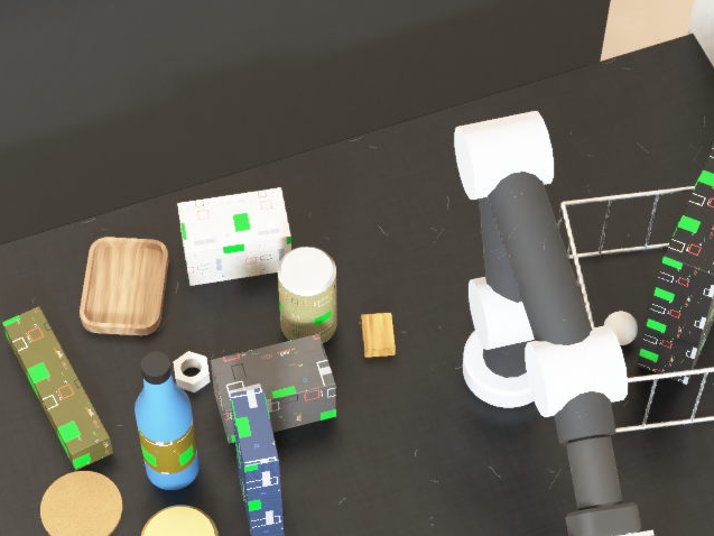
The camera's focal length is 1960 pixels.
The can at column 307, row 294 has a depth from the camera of 219 centimetres.
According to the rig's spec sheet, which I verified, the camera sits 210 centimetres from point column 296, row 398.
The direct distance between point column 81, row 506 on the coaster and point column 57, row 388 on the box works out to 13 centimetres.
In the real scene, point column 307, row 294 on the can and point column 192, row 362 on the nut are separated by 17 centimetres, point to point.
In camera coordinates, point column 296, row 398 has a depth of 210 centimetres.
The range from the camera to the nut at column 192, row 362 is 218 centimetres.
